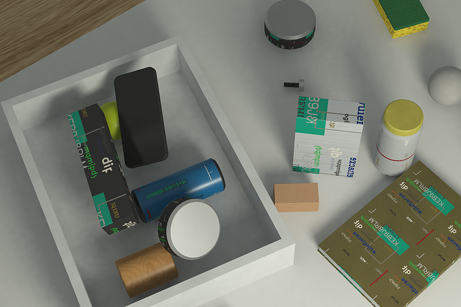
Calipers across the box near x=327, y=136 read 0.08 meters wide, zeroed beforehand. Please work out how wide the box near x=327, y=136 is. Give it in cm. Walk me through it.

True span ~ 8.0 cm, as given
There's nothing to calculate: the width is 8.0 cm.
